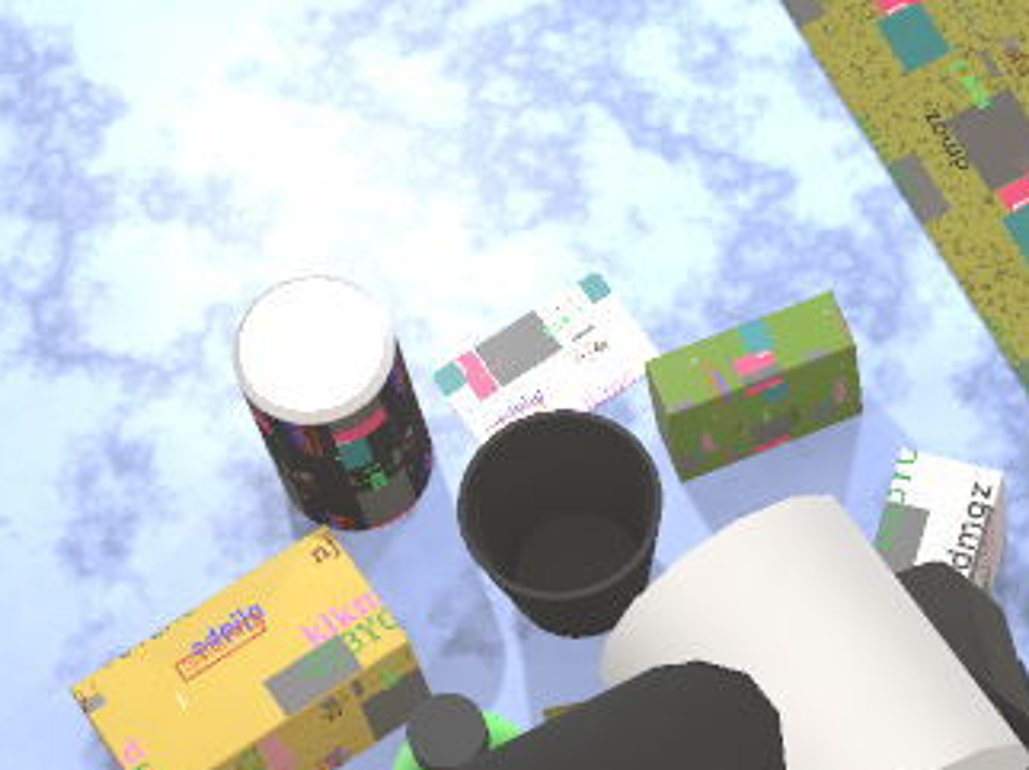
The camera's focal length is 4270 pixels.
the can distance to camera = 1.71 metres
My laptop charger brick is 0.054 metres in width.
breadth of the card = 0.05 metres
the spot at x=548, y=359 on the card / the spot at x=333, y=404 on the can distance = 0.16 metres
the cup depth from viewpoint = 1.82 metres
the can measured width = 0.06 metres
